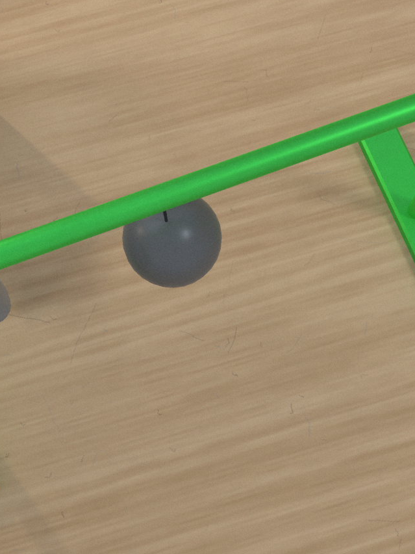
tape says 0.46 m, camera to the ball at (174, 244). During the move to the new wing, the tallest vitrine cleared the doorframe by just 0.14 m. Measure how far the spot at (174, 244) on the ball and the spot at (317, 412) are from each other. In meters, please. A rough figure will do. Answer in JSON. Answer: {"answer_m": 0.2}
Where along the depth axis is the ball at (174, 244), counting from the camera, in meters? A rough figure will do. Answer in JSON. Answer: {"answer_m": 0.46}
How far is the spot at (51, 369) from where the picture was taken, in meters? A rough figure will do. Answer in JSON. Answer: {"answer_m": 0.61}
